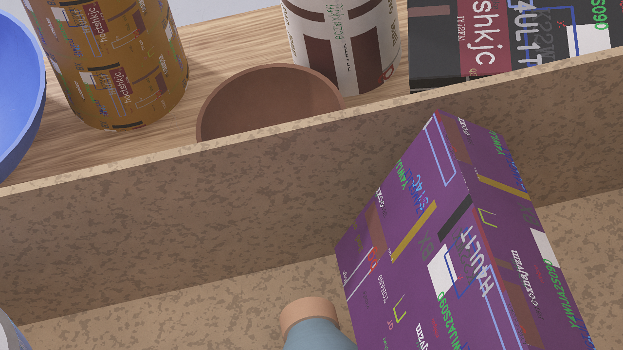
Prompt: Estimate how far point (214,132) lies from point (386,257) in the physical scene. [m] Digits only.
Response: 0.198

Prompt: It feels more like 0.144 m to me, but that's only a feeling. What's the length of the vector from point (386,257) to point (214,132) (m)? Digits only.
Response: 0.198

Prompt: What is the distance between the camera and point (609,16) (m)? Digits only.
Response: 0.653

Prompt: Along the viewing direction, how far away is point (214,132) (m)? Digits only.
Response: 0.741

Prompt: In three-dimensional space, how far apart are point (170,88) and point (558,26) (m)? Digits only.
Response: 0.241

